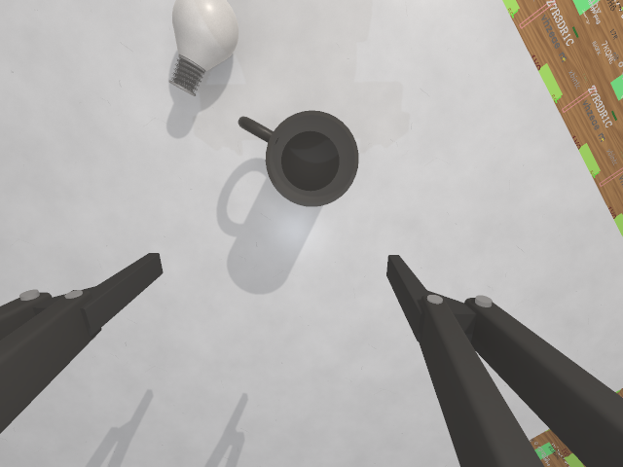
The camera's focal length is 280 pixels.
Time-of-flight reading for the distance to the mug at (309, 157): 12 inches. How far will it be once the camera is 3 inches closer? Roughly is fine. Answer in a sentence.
That would be 9 inches.
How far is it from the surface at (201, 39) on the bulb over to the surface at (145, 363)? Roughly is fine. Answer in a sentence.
I get 15 inches.
